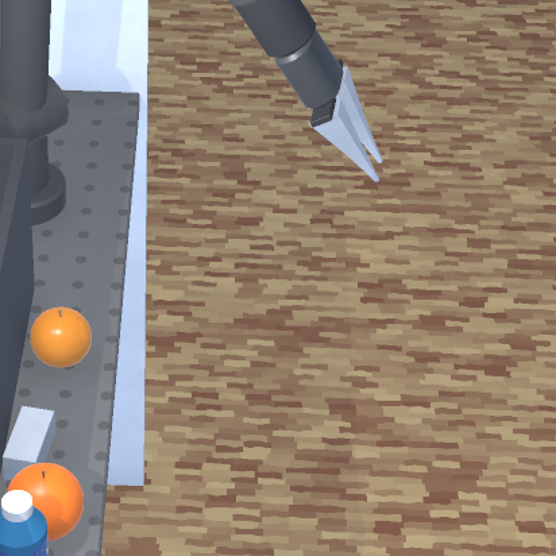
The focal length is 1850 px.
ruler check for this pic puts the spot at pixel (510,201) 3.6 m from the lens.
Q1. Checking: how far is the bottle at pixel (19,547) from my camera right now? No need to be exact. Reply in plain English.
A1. It's 1.8 m away.

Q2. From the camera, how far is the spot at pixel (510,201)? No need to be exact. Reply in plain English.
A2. Based on your figure, 3.6 m.

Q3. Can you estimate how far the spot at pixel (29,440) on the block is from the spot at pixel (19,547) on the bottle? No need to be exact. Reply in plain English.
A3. 0.2 m

